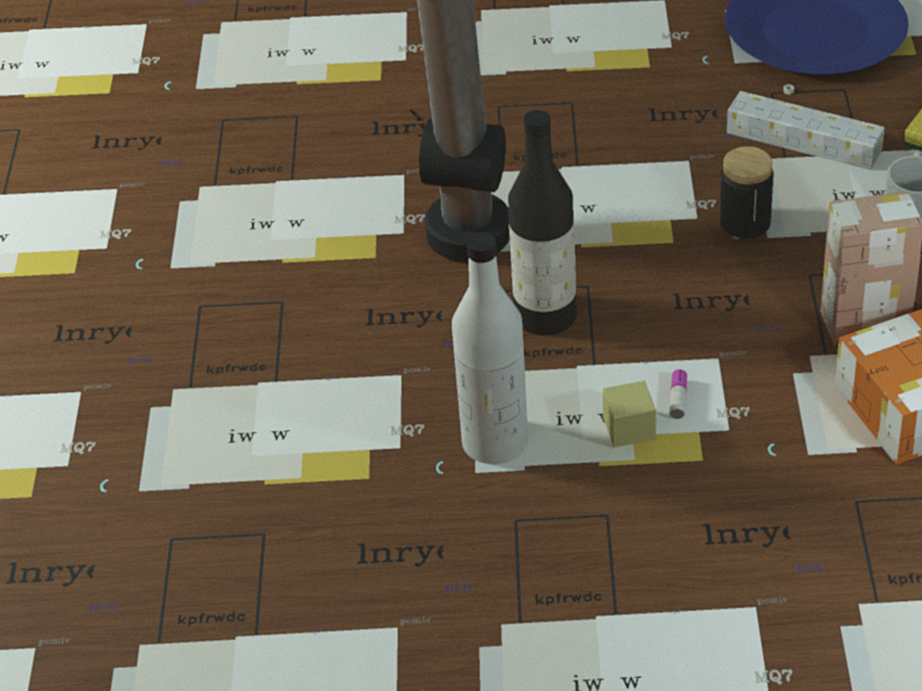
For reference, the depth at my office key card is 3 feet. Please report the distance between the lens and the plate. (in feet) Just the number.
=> 9.5
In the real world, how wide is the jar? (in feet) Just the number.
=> 0.2
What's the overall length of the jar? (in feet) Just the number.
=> 0.4
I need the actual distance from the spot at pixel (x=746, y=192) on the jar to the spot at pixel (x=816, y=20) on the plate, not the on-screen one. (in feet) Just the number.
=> 1.7
